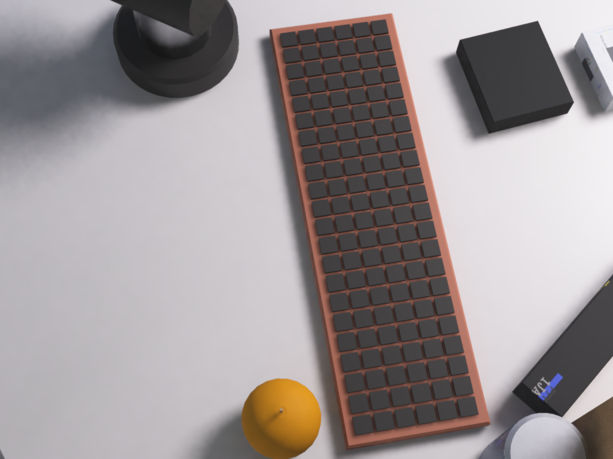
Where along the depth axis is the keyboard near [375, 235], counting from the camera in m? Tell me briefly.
0.915 meters.

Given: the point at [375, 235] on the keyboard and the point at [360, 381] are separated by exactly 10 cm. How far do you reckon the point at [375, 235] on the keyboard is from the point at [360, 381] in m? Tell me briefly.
Straight line: 0.1 meters.

